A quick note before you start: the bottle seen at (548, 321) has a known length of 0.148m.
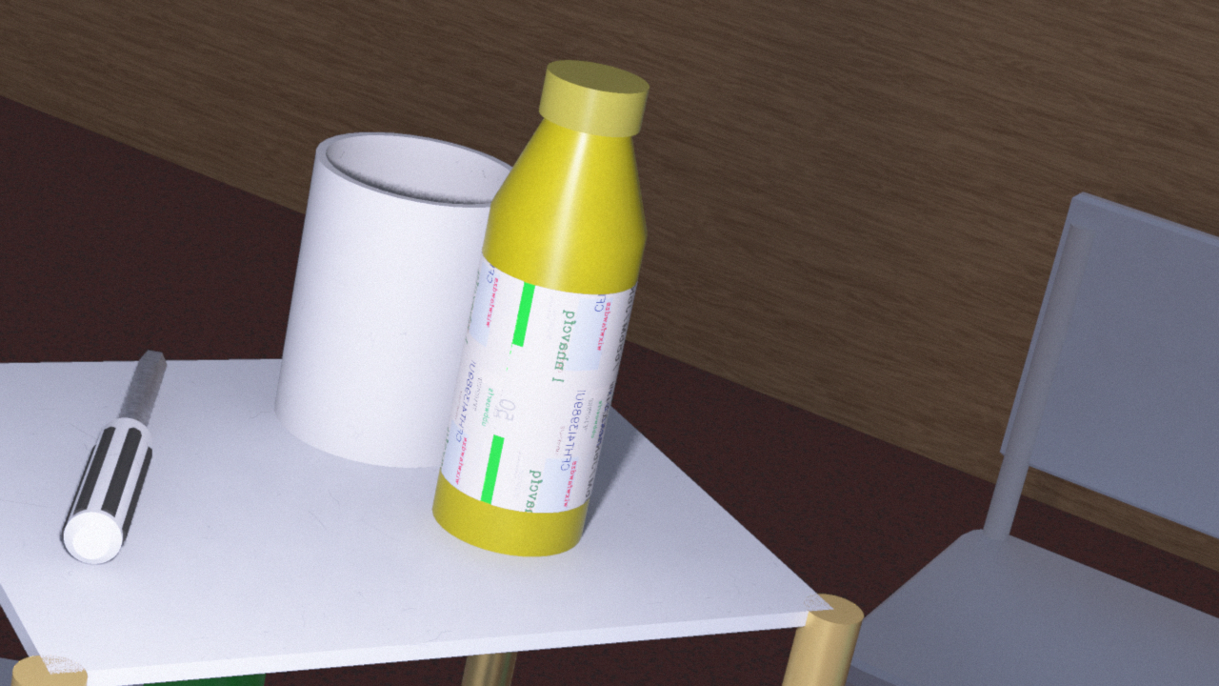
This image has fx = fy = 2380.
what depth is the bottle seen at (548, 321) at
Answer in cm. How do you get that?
True size ≈ 14.8 cm, as given
Opposite edges: (502, 552), (600, 64)
Size in the image = √((600 − 502)² + (552 − 64)²) = 498 px
Distance from the camera = focal length × true size / size in the image = 2380 × 14.8 / 498 = 70.7 cm
